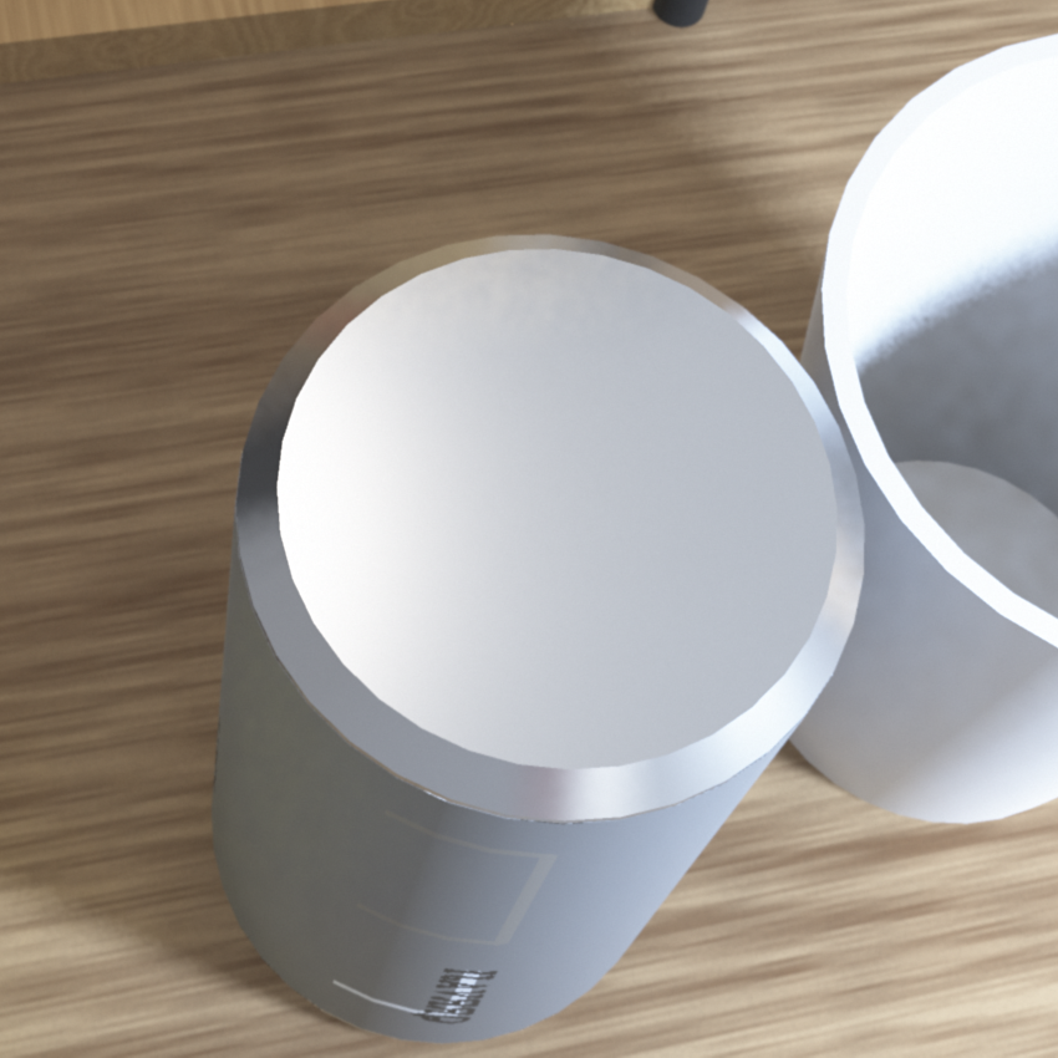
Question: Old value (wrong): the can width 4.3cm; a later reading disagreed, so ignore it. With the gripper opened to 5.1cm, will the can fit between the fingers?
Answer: No.

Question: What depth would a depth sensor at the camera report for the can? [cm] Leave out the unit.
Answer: 24.6

